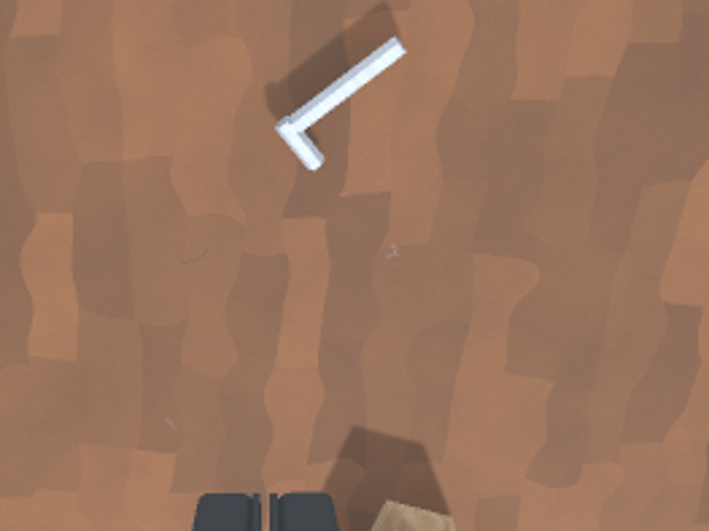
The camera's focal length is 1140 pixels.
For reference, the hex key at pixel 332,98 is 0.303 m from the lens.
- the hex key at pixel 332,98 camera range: 0.303 m
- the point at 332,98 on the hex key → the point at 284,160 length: 0.023 m
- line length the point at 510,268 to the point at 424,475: 0.077 m
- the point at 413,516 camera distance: 0.369 m
